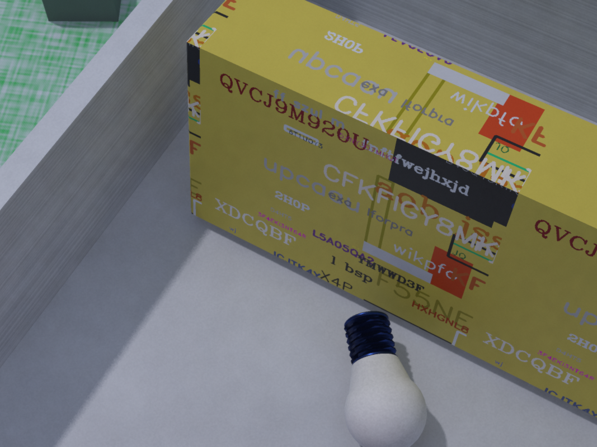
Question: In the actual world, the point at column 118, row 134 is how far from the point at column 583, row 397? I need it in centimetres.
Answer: Looks like 19.2 cm.

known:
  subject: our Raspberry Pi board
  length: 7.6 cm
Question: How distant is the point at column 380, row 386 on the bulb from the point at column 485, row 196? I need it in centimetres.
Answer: Somewhere around 7.8 cm.

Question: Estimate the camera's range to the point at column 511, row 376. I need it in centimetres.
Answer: Depth: 39.2 cm.

